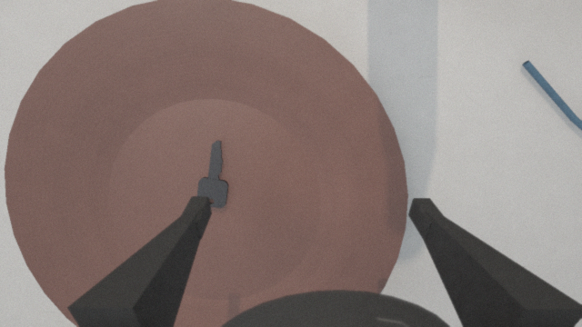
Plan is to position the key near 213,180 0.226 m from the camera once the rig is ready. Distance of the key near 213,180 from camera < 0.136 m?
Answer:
No
